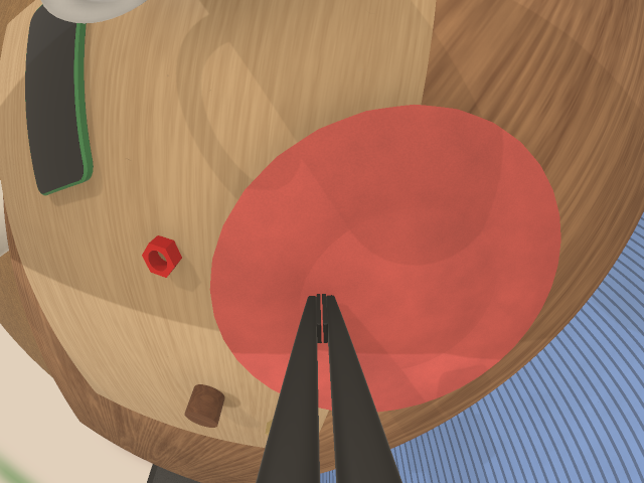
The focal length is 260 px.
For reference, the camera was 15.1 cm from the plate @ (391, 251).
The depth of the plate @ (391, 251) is 15.1 cm.
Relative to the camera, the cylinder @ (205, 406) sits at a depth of 20.8 cm.
